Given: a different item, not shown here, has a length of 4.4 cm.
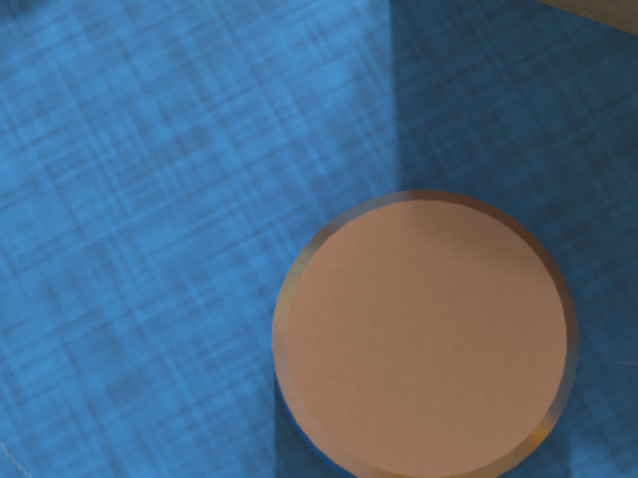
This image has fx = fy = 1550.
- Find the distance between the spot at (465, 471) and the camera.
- The camera depth at the spot at (465, 471) is 41.7 cm.
